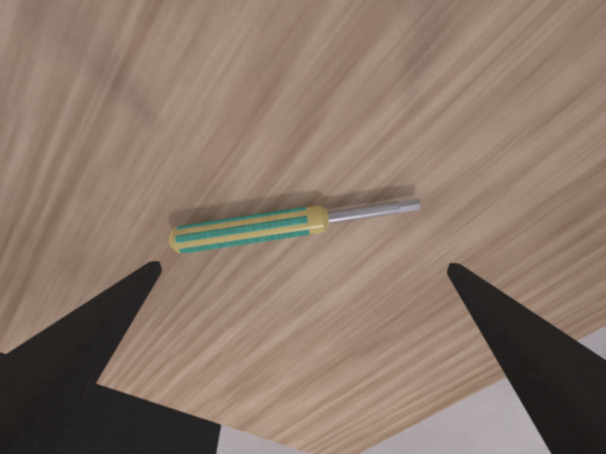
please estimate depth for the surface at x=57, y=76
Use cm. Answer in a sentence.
The depth at the surface at x=57, y=76 is 11.4 cm.

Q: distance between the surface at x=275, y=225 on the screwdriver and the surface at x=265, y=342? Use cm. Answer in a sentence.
Going straight from the surface at x=275, y=225 on the screwdriver to the surface at x=265, y=342 covers 10.4 cm.

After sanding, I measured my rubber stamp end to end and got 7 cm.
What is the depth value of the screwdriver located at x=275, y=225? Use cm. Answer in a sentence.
Measured from the camera, the screwdriver located at x=275, y=225 is 13.8 cm away.

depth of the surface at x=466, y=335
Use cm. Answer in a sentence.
The distance from the camera to the surface at x=466, y=335 is 20.8 cm.

